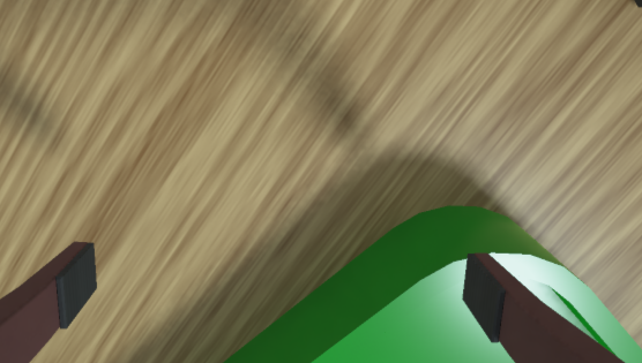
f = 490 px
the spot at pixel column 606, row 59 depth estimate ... 162 mm
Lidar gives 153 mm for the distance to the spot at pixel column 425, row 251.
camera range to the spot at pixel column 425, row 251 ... 153 mm
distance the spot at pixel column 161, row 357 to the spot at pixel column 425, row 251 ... 108 mm
